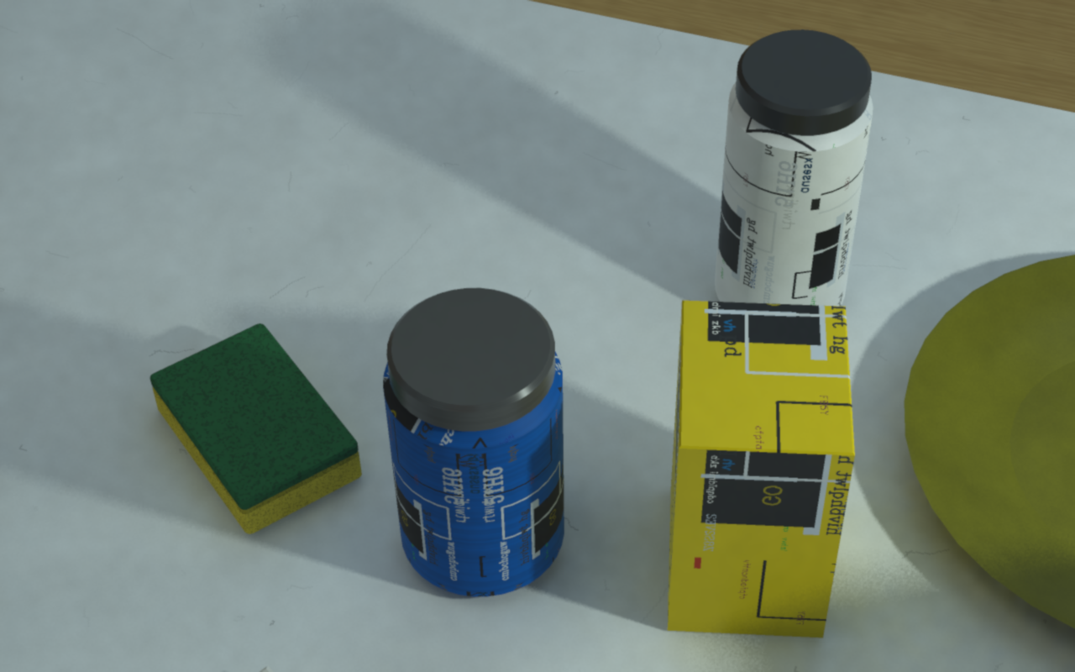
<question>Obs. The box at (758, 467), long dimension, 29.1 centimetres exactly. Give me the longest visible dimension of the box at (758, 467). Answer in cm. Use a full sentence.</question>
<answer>The longest visible dimension of the box at (758, 467) is 29.1 centimetres.</answer>
